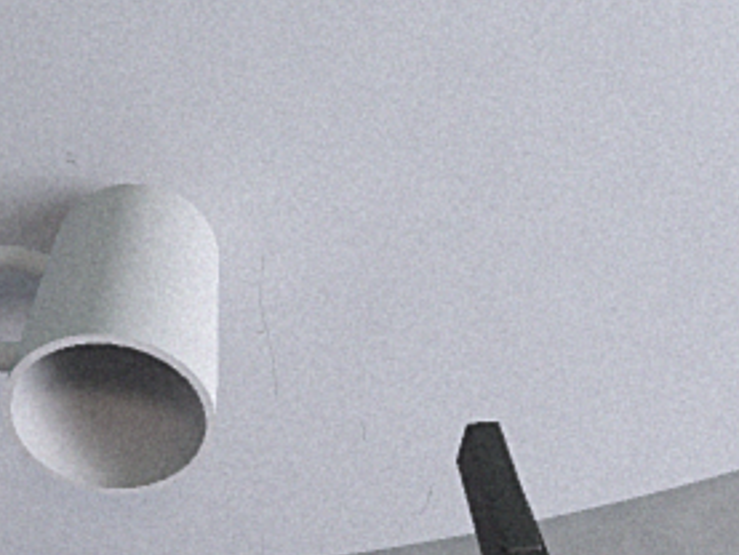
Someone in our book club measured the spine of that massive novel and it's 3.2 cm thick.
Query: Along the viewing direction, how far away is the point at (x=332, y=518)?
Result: About 41.7 cm
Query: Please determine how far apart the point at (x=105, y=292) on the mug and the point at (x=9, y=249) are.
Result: About 6.9 cm
